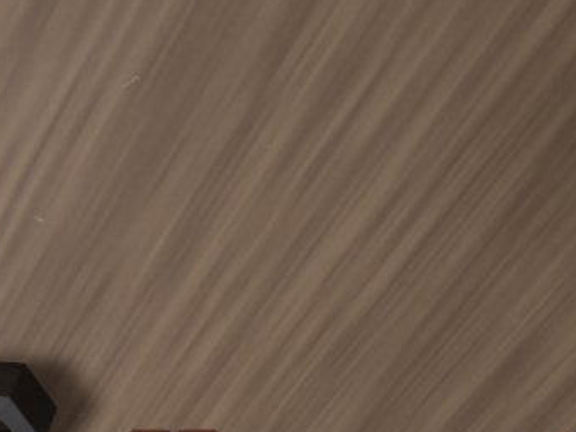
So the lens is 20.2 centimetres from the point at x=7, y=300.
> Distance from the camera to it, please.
The camera is 20.2 centimetres from the point at x=7, y=300.
